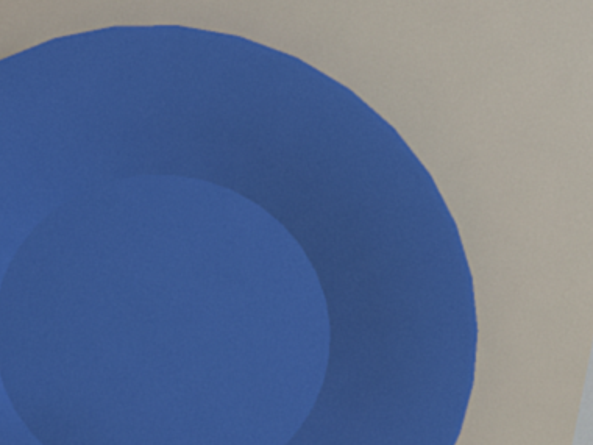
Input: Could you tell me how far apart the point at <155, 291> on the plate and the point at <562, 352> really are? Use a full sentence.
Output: A string stretched from the point at <155, 291> on the plate to the point at <562, 352> would measure 140 mm.
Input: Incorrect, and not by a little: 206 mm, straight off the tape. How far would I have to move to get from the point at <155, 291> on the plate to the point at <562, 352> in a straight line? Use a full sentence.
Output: Taking depth into account, the point at <155, 291> on the plate and the point at <562, 352> are 206 mm apart.
